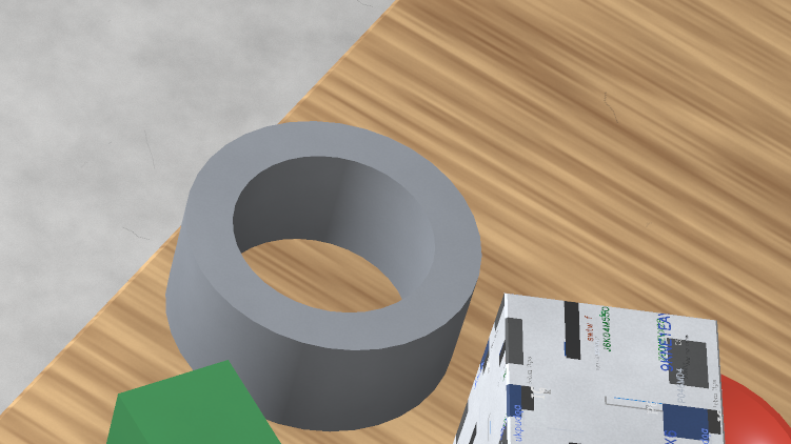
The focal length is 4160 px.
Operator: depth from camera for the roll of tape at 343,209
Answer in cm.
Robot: About 158 cm.
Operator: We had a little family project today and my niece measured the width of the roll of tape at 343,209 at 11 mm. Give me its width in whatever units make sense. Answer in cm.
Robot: 11 mm can't be right. It looks like about 11 cm.
